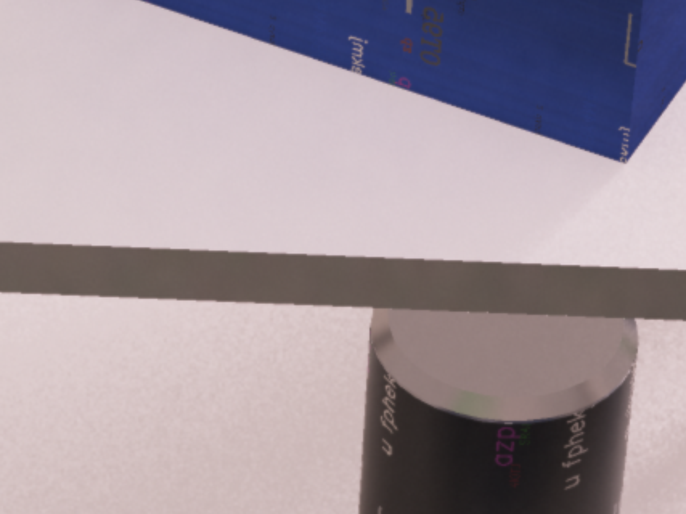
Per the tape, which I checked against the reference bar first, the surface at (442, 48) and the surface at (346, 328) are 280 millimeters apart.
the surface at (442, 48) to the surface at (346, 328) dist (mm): 280
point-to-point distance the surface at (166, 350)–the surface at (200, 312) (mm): 17
